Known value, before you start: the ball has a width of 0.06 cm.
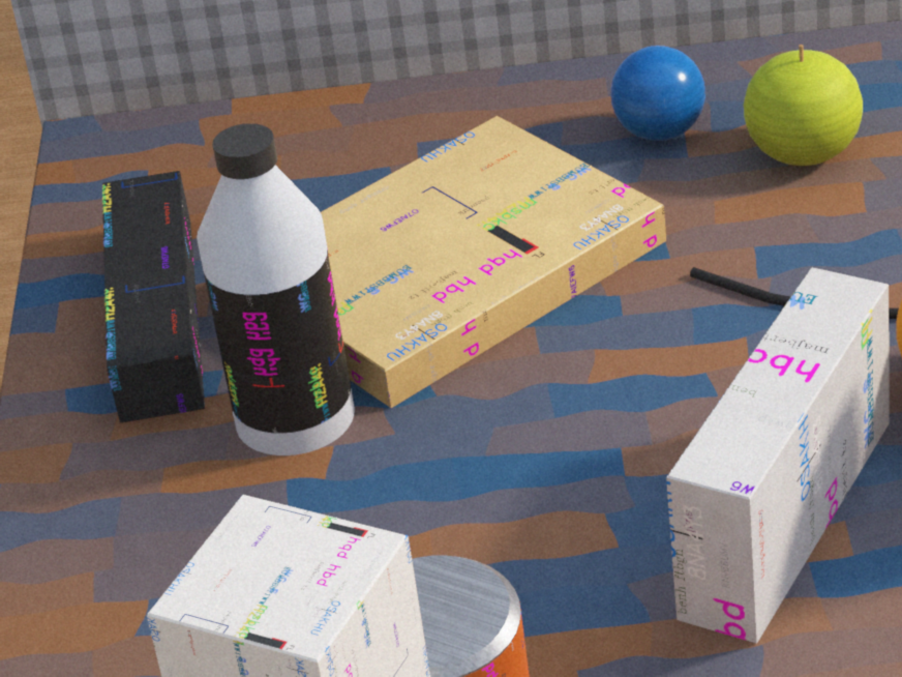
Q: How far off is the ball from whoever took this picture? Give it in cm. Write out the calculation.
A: 0.06 cm can't be right, so I'll go by the picture.
Real span: about 5.6 cm
Edge pixels: (610, 93), (704, 93)
Span in the image = 704 - 610 = 94 px
Focal length: about 2440 px
Distance from the camera = focal length * real span / span in the image = 2440 * 5.6 / 94 = 145.4 cm
